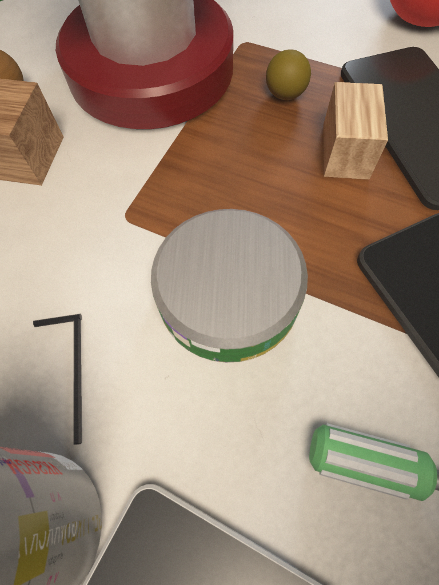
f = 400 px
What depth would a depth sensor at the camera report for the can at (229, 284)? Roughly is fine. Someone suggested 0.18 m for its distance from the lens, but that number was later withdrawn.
0.21 m

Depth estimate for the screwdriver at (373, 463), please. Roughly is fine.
0.18 m

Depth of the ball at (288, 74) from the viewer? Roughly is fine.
0.29 m

